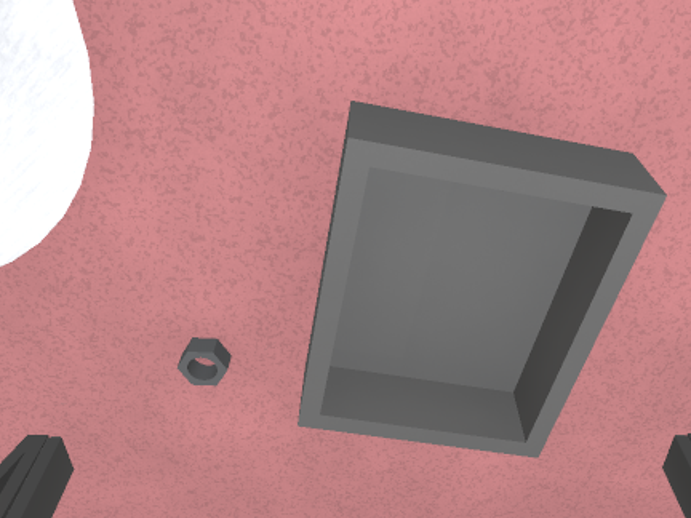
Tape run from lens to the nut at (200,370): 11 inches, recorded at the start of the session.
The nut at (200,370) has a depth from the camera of 11 inches.
